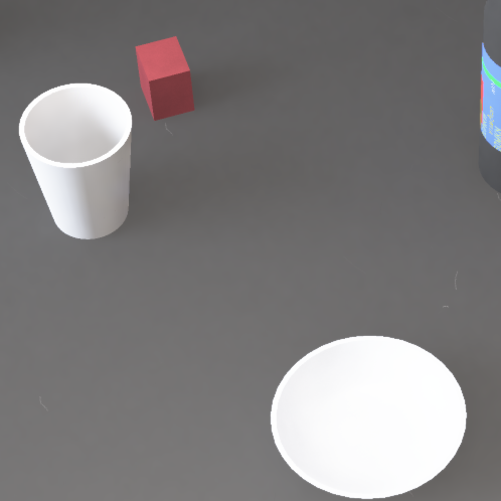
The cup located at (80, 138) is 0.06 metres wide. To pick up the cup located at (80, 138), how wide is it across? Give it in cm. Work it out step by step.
Real span = 6.0 cm, as given
There's nothing to calculate: the width is 6.0 cm.
